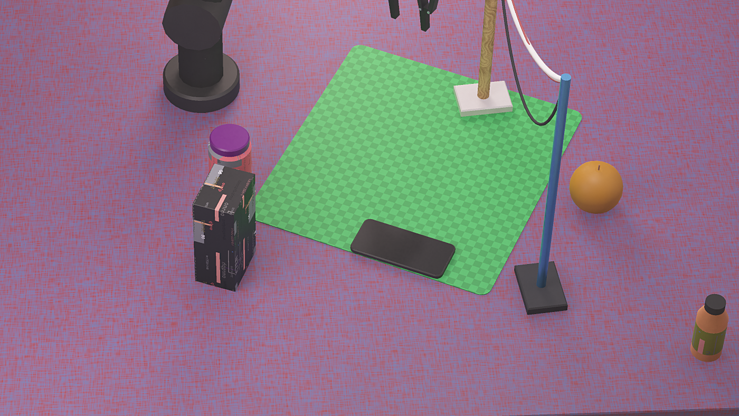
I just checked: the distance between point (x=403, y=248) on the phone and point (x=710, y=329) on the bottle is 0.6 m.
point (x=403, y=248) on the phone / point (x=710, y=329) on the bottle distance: 0.6 m.
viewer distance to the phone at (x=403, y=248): 4.4 m.
